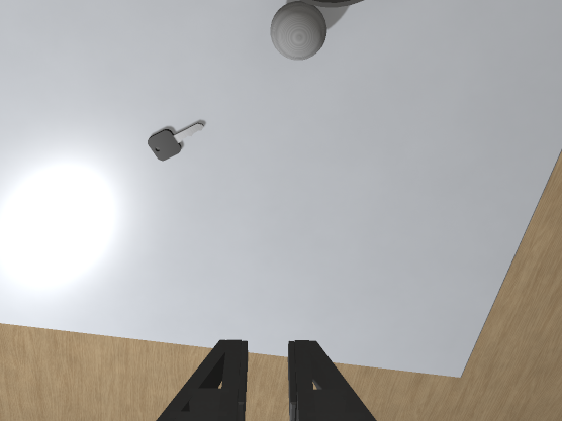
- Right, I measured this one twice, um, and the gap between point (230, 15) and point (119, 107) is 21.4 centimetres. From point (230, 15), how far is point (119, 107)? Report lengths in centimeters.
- 21.4 centimetres
